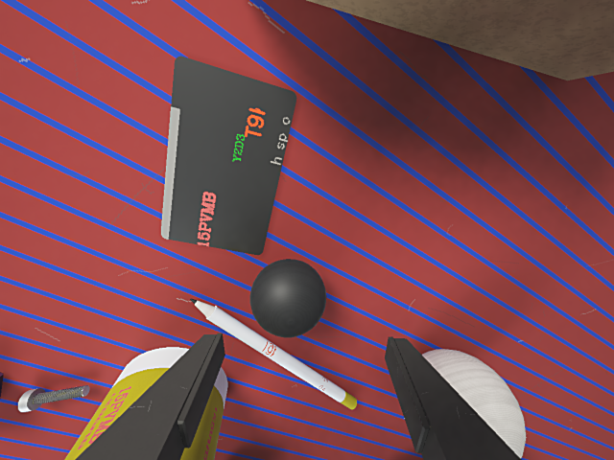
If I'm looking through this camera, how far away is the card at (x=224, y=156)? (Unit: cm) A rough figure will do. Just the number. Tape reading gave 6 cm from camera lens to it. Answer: 6
